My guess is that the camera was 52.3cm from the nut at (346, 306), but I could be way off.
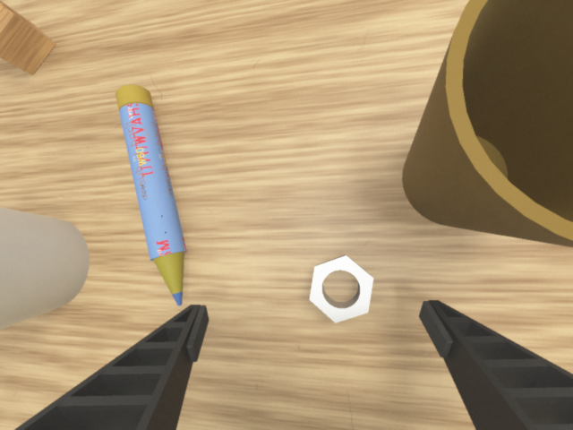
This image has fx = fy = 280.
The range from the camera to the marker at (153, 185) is 14cm.
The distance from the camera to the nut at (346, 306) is 12.3cm.
